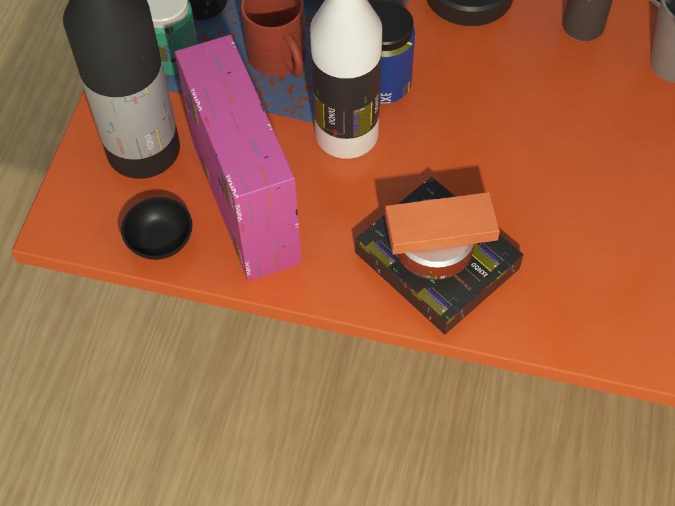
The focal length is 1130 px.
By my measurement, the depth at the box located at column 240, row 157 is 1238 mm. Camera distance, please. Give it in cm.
123.8
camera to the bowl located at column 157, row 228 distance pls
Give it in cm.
141.1
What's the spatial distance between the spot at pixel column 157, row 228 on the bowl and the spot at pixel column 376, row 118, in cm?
30.8
